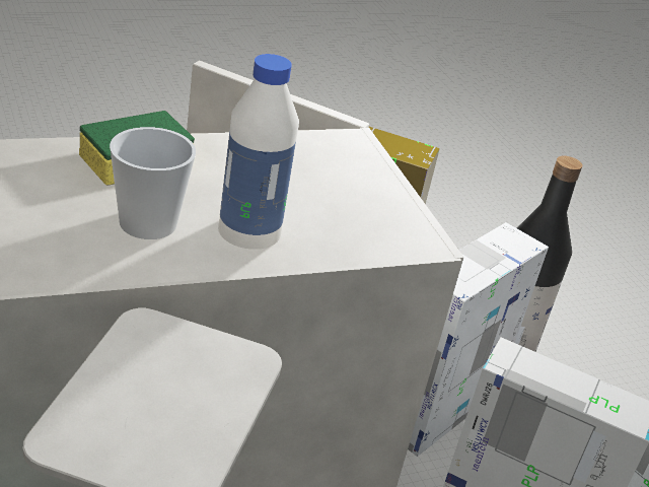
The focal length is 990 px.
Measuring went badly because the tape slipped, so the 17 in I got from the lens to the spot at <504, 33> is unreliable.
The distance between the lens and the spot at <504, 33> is 88.6 in.
